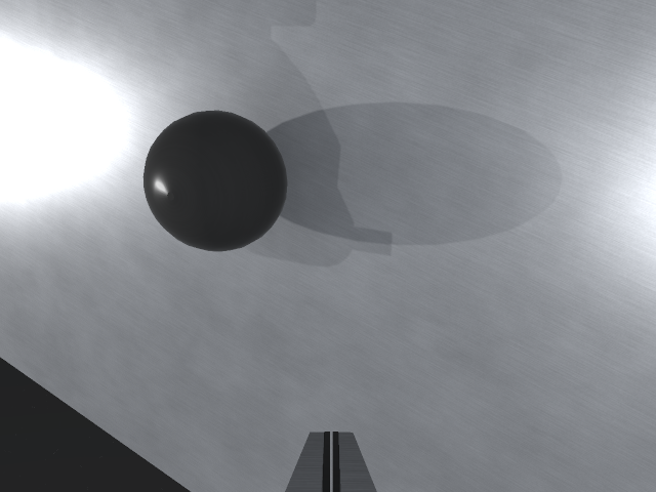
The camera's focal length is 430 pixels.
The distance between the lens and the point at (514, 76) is 17.9 cm.
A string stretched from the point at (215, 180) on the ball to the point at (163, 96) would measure 10.2 cm.
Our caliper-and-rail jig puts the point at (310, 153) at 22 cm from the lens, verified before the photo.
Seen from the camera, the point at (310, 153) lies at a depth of 22 cm.
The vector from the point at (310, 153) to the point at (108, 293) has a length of 19.1 cm.
